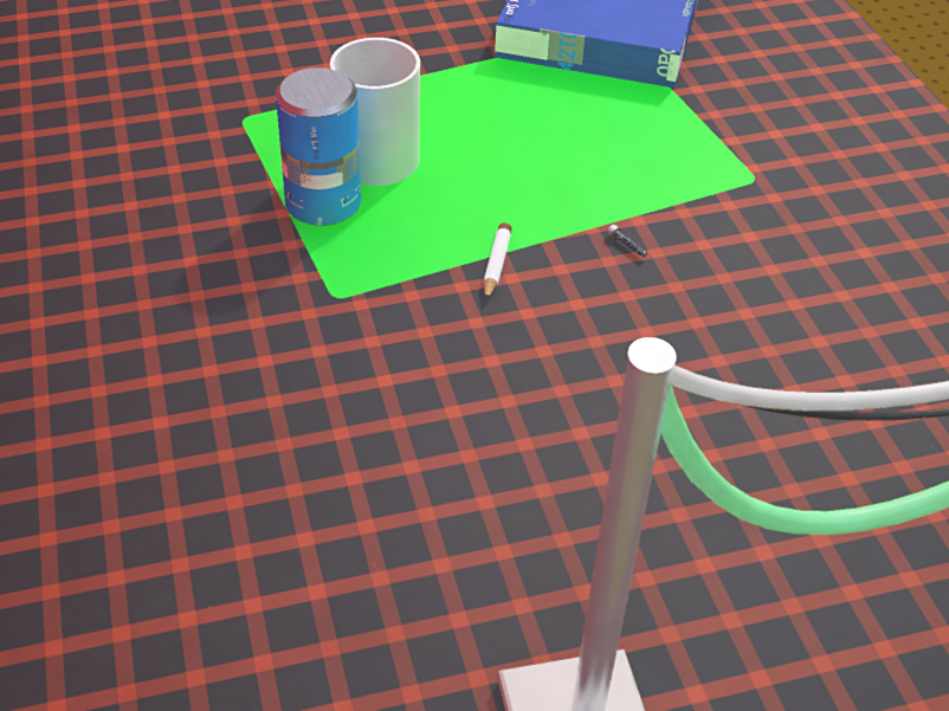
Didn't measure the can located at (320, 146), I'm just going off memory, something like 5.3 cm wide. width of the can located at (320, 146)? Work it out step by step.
Depth ≈ 105.8 cm
Edges: (280, 149), (359, 144)
Apparent span = sqrt((359 - 280)^2 + (149 - 144)^2) = 79 px
Focal length ≈ 1300 px
True span = depth * apparent span / focal length = 105.8 * 79 / 1300 = 6.4 cm
